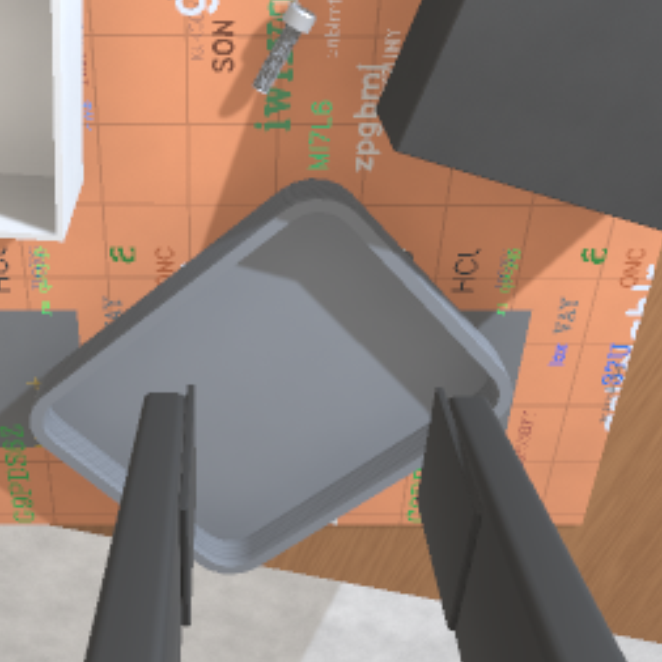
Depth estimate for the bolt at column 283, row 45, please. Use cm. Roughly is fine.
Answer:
33
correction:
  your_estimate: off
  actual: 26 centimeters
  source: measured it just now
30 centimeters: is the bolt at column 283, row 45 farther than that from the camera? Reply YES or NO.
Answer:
NO.
